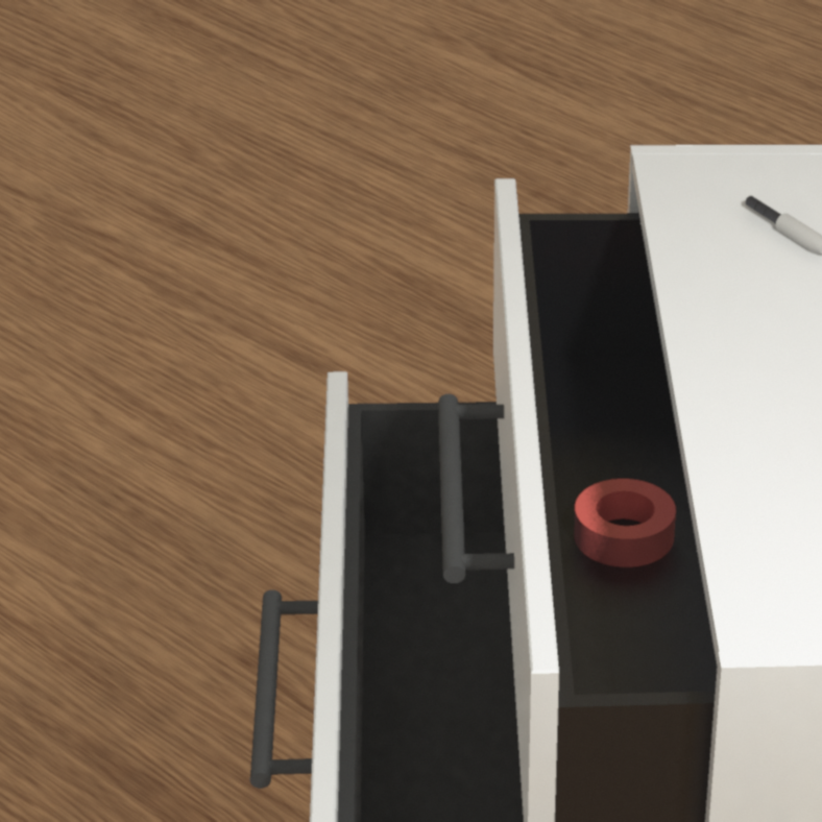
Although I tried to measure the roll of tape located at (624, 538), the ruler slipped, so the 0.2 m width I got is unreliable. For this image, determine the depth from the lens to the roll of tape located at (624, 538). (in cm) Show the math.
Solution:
Actual size ≈ 5.4 cm
Opposite edges: (575, 523), (674, 523)
Apparent size = 674 - 575 = 99 px
Focal length ≈ 2390 px
Depth = focal length · actual size / apparent size = 2390 · 5.4 / 99 = 130.4 cm
